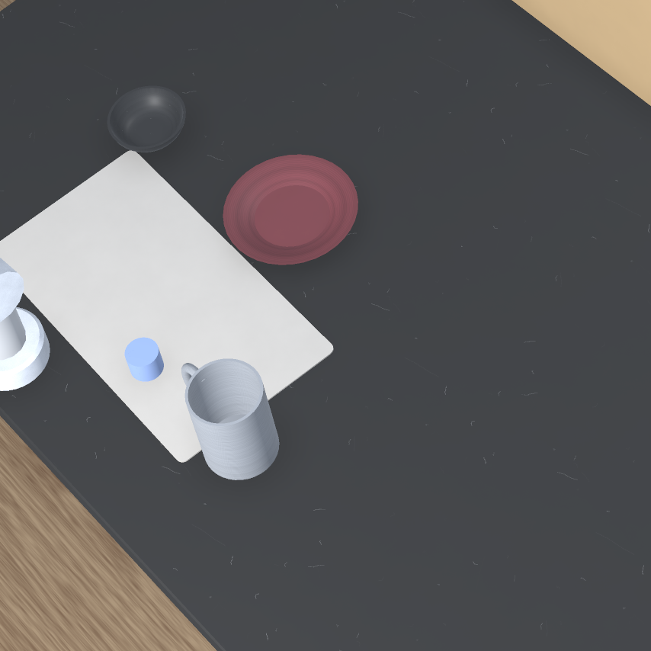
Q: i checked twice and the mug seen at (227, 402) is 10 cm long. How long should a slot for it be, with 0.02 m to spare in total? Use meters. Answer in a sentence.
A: That would be 0.12 m.
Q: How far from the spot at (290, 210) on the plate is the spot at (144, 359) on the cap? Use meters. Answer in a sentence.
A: In the real scene, the spot at (144, 359) on the cap and the spot at (290, 210) on the plate are separated by 0.2 m, point to point.
